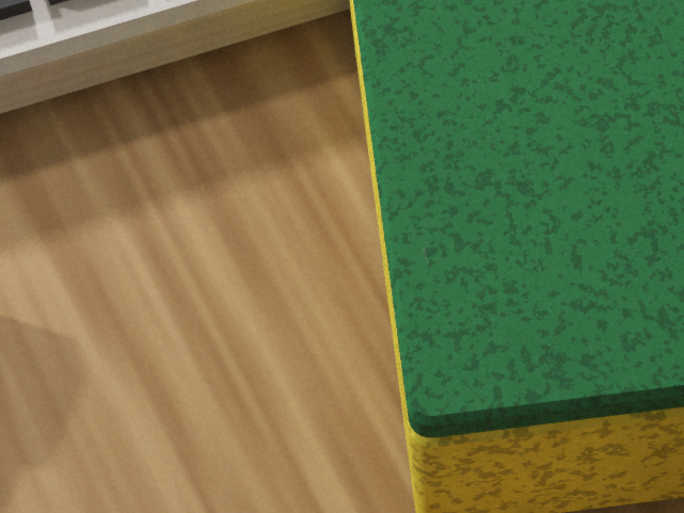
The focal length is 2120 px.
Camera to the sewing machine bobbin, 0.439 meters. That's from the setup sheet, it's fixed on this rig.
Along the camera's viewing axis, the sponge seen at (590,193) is 0.304 meters out.
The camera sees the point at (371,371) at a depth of 0.336 meters.
